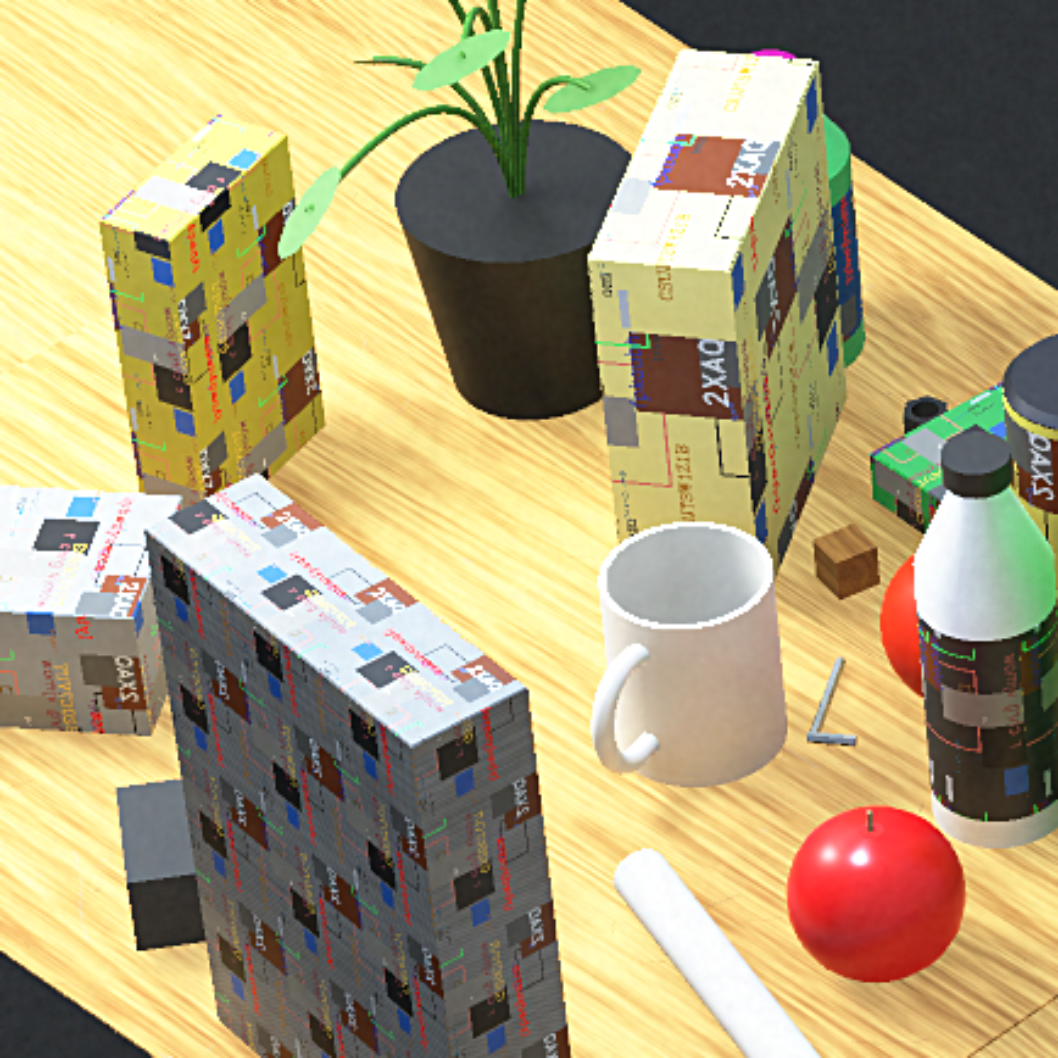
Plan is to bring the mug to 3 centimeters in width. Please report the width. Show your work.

Depth ≈ 363.4 cm
Endpoints: (608, 654), (778, 654)
Span in the image = 778 − 608 = 170 px
Focal length ≈ 8370 px
True span = depth × span in the image / focal length = 363.4 × 170 / 8370 = 7.4 cm
